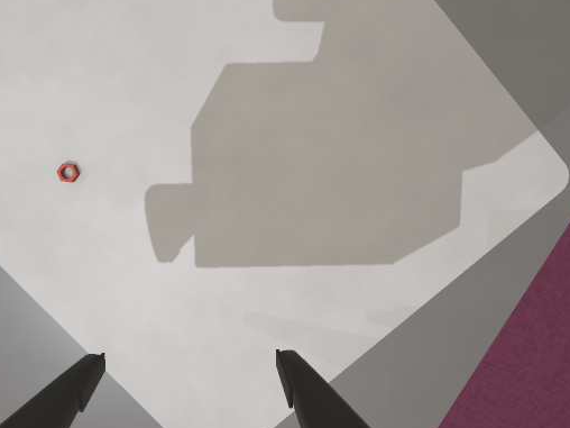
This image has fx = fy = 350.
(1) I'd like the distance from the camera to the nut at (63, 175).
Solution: Roughly 16.8 centimetres.
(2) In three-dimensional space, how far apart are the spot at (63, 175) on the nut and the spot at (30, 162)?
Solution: Roughly 2 centimetres.
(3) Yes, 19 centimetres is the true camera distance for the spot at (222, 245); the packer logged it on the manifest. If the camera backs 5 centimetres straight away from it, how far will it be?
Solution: 24 centimetres.
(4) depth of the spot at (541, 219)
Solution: Roughly 22.4 centimetres.
